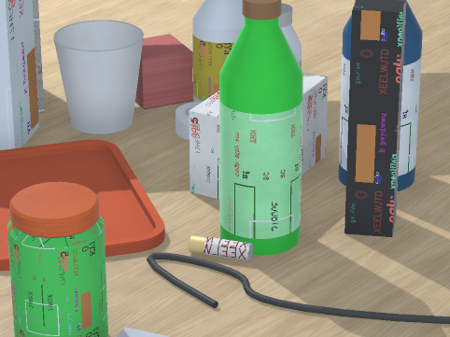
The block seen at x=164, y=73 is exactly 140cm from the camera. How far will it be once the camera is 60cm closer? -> That would be 80cm.
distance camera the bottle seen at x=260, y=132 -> It's 113cm away.
